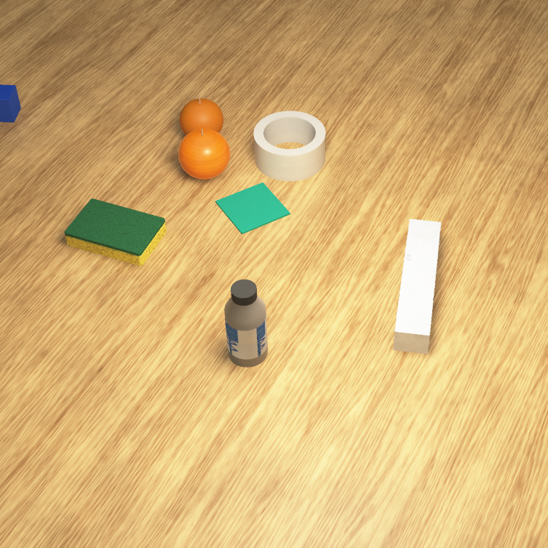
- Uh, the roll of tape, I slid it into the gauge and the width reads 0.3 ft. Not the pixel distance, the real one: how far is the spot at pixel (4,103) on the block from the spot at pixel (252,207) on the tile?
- about 1.3 ft
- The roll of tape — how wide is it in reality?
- 0.3 ft
